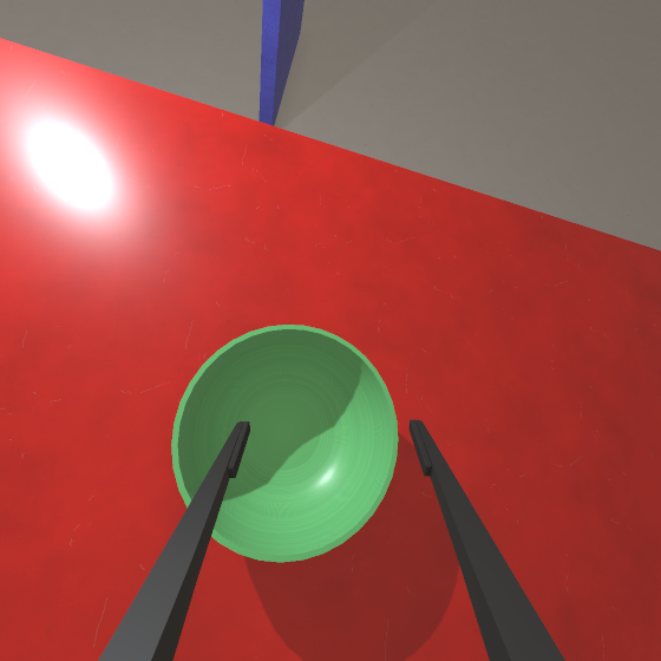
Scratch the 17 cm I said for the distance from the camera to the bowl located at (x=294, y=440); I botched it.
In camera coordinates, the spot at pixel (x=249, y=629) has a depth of 20 cm.
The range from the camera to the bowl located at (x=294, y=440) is 23 cm.
